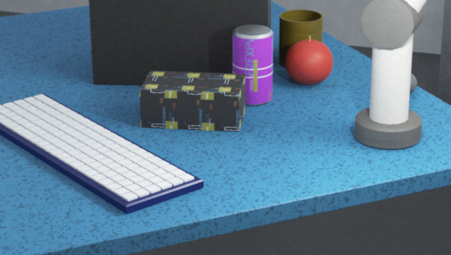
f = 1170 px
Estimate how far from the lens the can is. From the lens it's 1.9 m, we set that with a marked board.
1.9 m.
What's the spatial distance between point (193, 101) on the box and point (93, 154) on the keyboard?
About 0.2 m.
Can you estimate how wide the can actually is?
About 0.07 m.
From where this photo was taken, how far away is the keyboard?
About 1.71 m.
